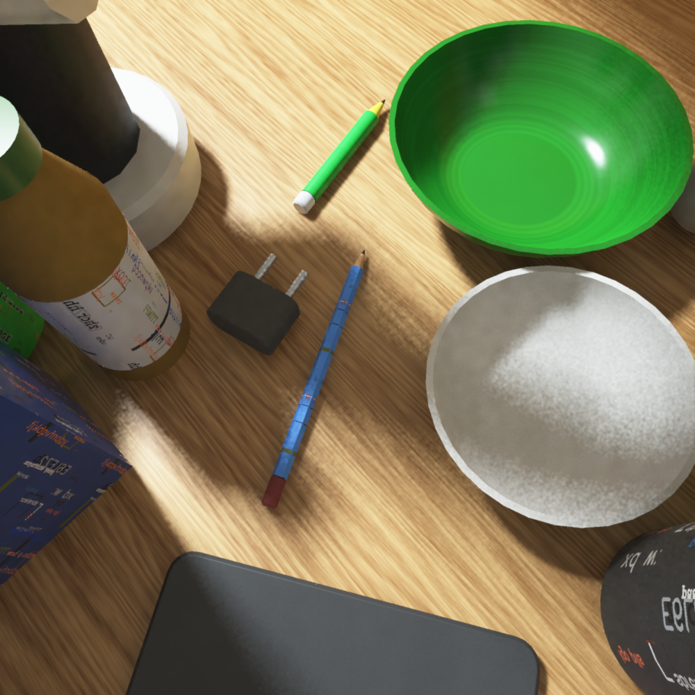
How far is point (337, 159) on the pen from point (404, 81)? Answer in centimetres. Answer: 5.3cm
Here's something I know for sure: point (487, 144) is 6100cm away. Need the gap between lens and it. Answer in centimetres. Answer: About 32.9cm, going by the photo. Is 6100cm a typo?
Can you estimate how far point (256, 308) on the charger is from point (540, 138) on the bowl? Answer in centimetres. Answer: 19cm
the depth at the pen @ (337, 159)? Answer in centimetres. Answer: 32.1cm
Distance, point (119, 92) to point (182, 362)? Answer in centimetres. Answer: 13.1cm
